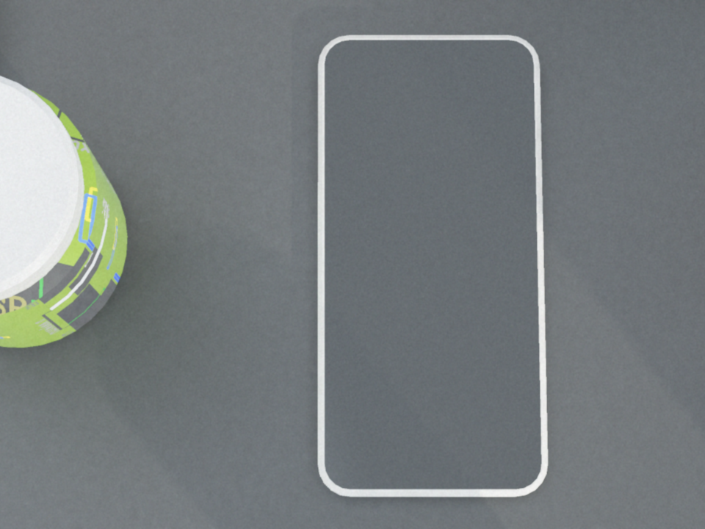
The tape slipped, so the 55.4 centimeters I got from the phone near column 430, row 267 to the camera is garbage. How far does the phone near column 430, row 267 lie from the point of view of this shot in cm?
About 55.9 centimeters from the camera.

